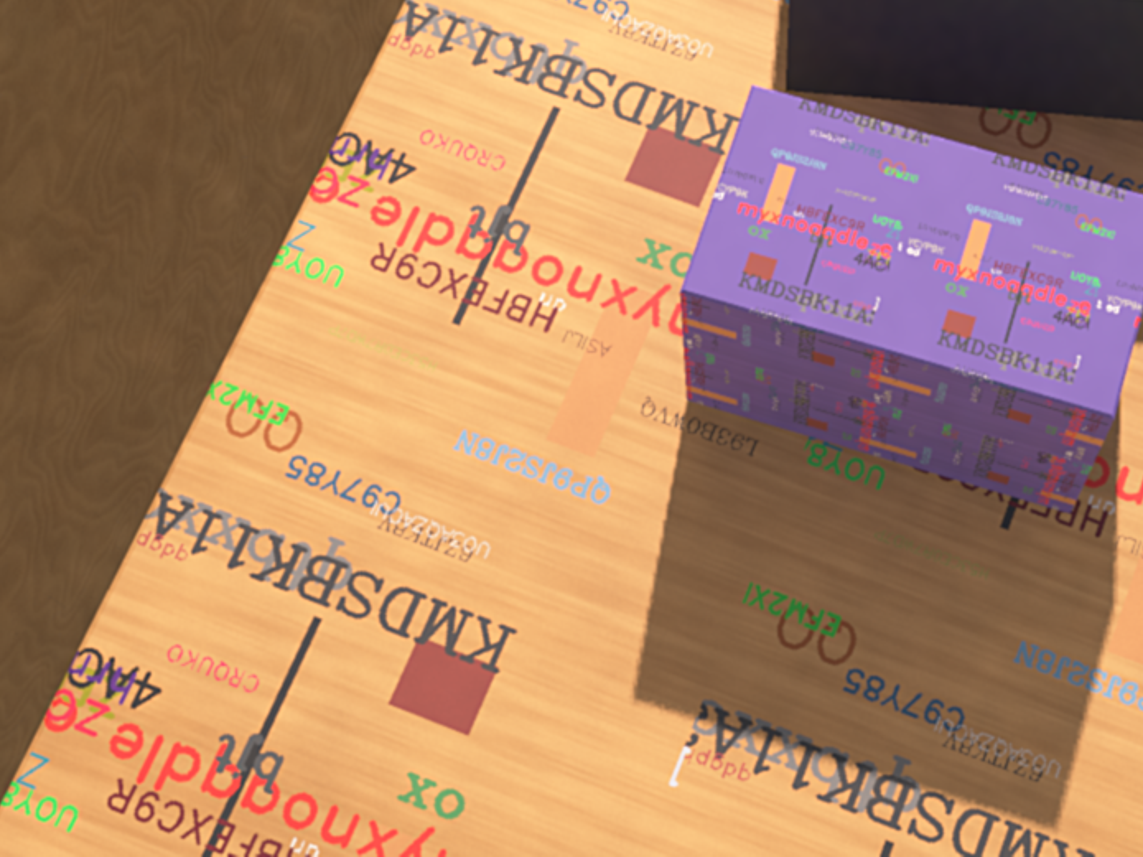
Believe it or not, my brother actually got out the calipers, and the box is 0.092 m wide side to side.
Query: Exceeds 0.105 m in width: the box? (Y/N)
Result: N.
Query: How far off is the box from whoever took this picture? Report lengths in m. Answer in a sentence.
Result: Along the camera's viewing axis, the box is 0.485 m out.
